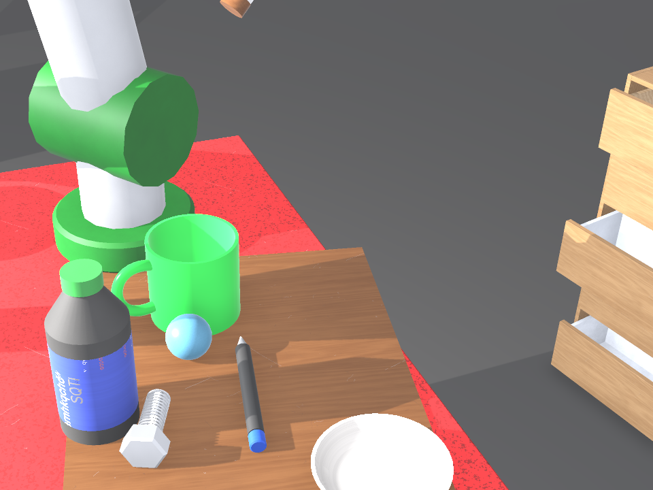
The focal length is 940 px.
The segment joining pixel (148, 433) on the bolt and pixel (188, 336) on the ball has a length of 11.5cm.
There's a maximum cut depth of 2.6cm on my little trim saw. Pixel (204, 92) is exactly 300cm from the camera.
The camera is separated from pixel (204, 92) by 300cm.
